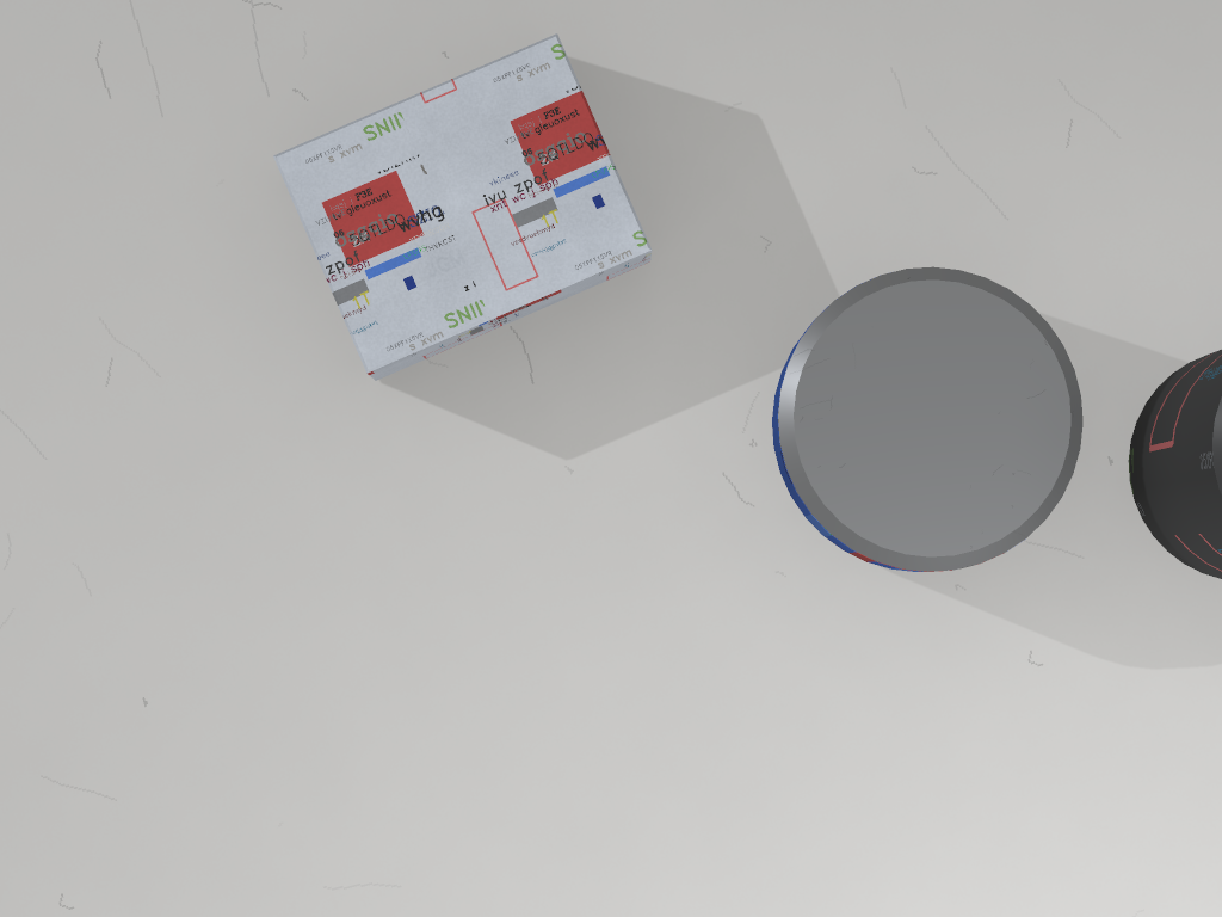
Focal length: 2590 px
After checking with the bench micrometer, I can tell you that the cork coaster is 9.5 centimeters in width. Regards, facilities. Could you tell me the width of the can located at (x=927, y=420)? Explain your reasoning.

Depth ≈ 71.9 cm
Opposite edges: (772, 419), (1082, 419)
Span in the image = 1082 - 772 = 310 px
Actual span = depth × span in the image / focal length = 71.9 × 310 / 2590 = 8.6 cm
